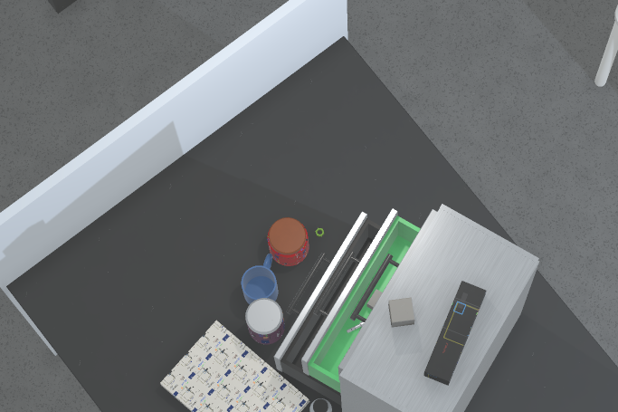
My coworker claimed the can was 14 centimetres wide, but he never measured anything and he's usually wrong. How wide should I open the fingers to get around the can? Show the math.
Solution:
Depth: about 395.0 cm
Endpoints: (247, 325), (282, 317)
Size in pixels = sqrt((282 - 247)^2 + (325 - 317)^2) = 36 px
Focal length: about 2000 px
Actual size = depth * size in pixels / focal length = 395.0 * 36 / 2000 = 7.1 cm
